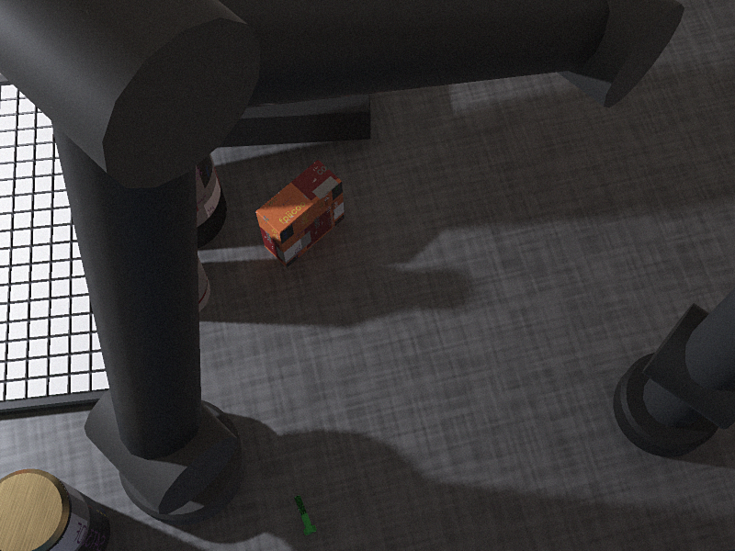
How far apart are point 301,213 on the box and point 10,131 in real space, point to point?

33.2 centimeters

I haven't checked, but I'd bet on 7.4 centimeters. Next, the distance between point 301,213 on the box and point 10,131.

33.2 centimeters

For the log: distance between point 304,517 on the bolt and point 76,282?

30.7 centimeters

